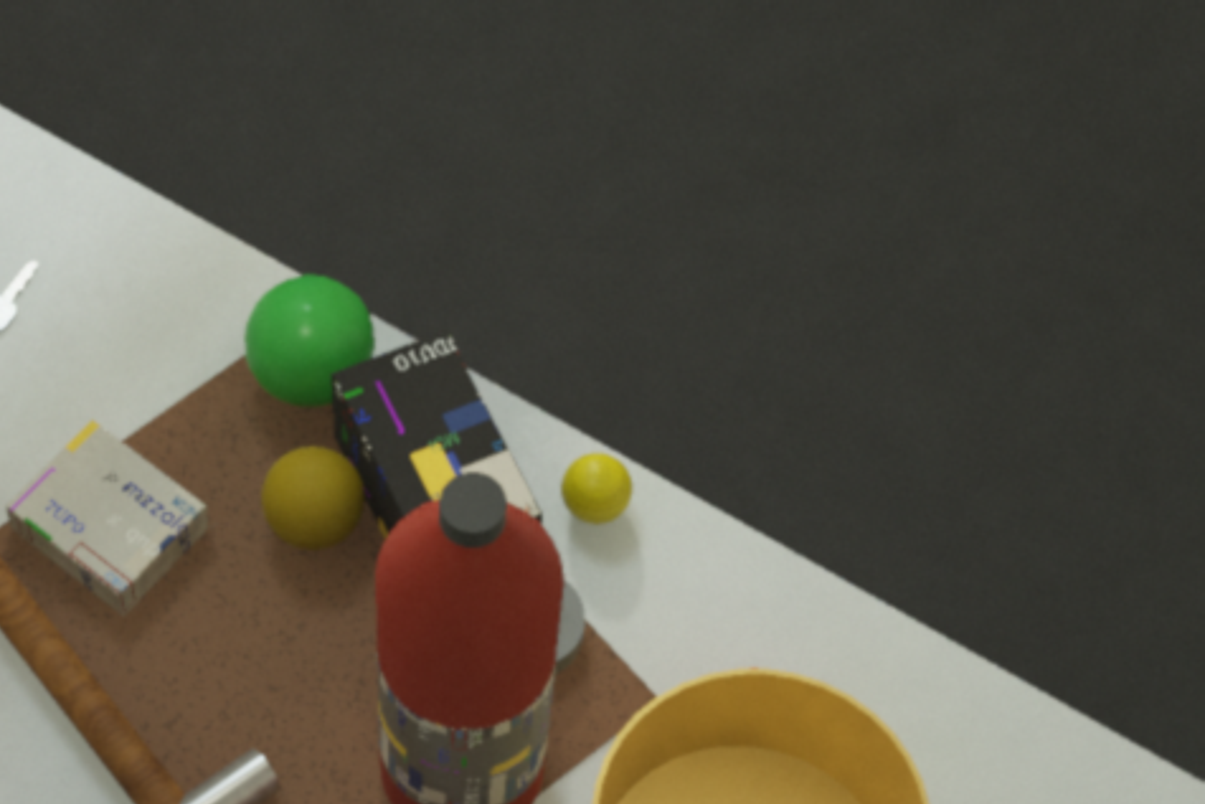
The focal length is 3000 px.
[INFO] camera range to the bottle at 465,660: 1.38 m
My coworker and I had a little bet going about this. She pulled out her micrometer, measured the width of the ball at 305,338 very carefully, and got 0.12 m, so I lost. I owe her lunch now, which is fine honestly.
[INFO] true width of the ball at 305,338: 0.12 m
